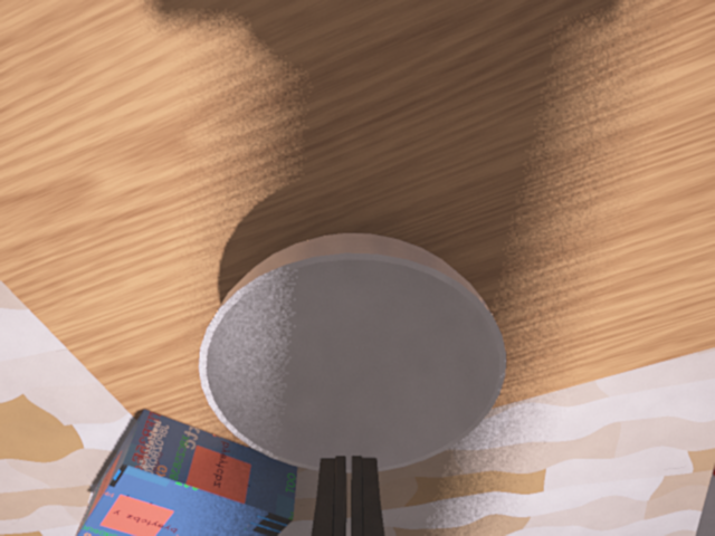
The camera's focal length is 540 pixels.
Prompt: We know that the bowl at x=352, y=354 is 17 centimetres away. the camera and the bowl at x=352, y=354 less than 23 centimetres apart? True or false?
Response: True.

